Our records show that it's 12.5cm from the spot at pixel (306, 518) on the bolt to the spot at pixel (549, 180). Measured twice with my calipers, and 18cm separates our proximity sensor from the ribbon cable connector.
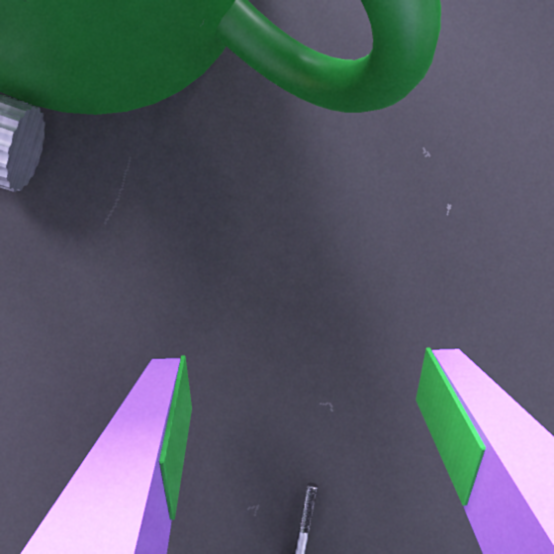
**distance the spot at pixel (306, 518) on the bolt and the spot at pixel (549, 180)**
12.5cm

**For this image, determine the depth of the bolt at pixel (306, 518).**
Approx. 12.6cm

